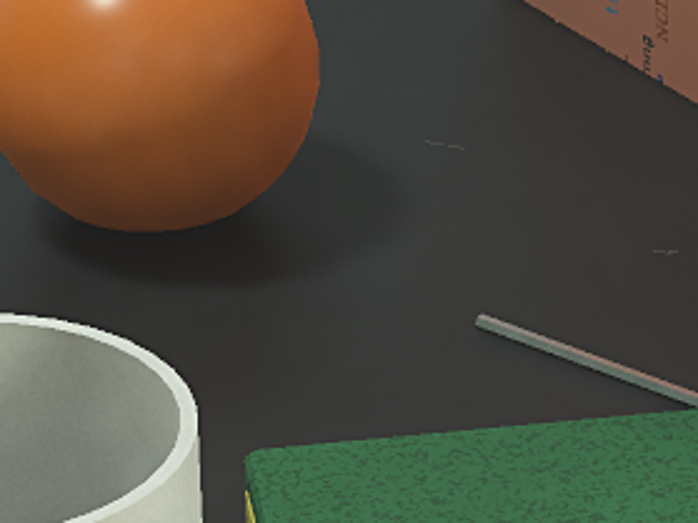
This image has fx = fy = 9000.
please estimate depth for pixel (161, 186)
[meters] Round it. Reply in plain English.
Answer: Roughly 1.8 m from the viewpoint.
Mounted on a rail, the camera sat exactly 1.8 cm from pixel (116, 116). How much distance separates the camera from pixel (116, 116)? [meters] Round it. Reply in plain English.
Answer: I think there's been a mix-up: it looks like 1.8 m, not 1.8 cm.
